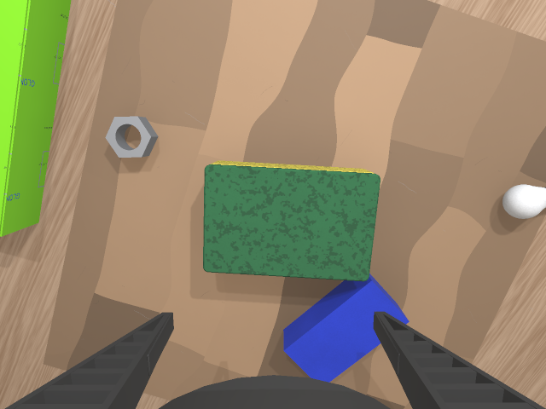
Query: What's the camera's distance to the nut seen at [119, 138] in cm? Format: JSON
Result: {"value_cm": 22.8}
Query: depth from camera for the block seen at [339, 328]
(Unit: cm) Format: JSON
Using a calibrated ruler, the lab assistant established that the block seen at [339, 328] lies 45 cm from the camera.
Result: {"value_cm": 45}
